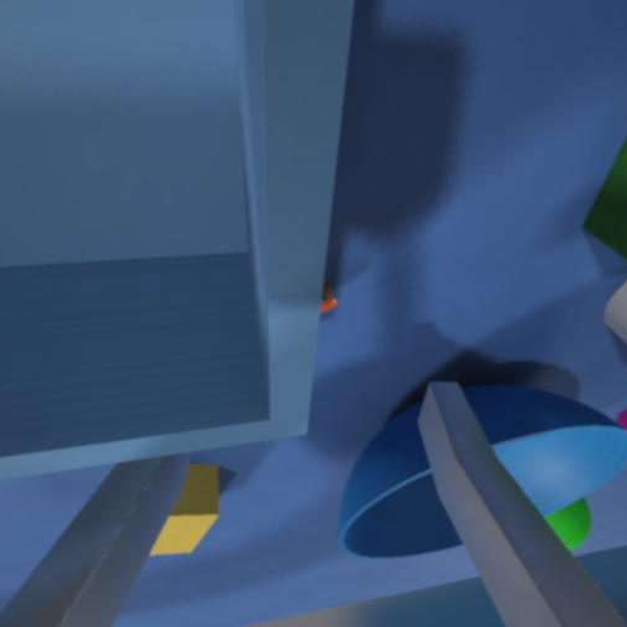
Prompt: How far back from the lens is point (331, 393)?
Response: Roughly 7 inches from the viewpoint.

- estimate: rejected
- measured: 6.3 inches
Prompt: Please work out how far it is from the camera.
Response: 6.3 inches.

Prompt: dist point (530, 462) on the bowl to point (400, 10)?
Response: I get 8.6 inches.

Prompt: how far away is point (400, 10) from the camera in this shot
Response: That's 2.8 inches.

